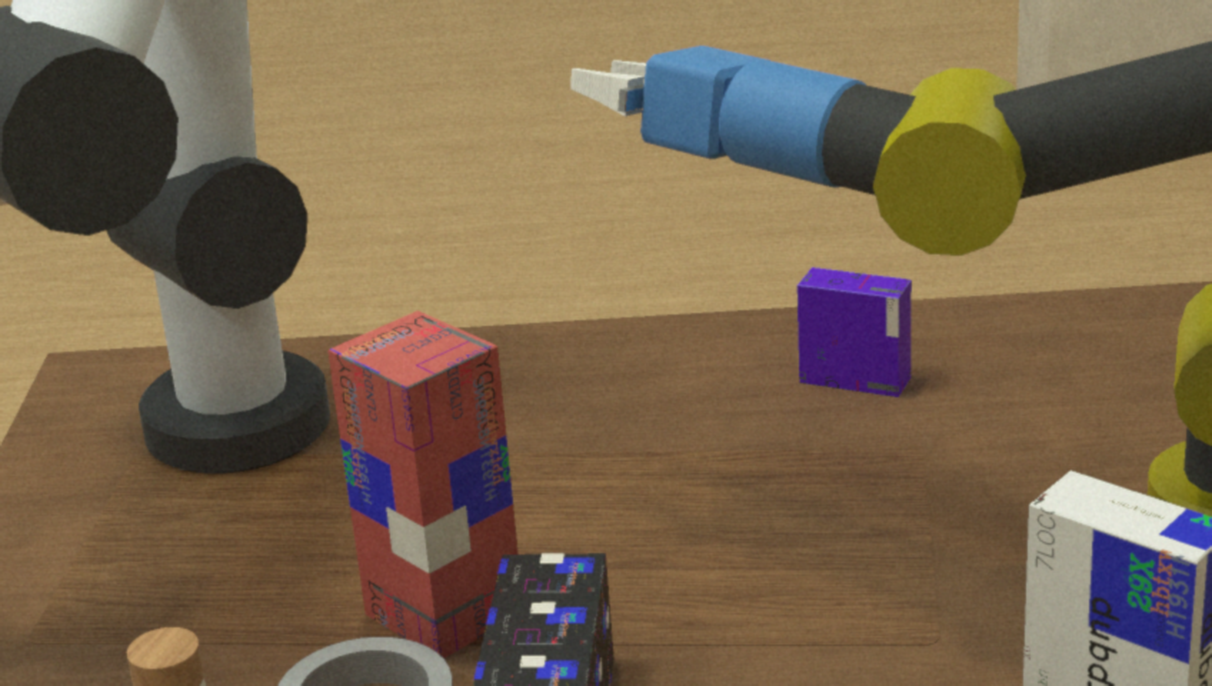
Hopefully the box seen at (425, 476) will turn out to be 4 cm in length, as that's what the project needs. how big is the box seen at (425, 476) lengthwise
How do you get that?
Distance from the camera ≈ 123.8 cm
Edge pixels: (408, 315), (455, 650)
Span in pixels = √((455 − 408)² + (650 − 315)²) = 338 px
Focal length ≈ 2050 px
Actual span = distance from the camera × span in pixels / focal length = 123.8 × 338 / 2050 = 20.4 cm
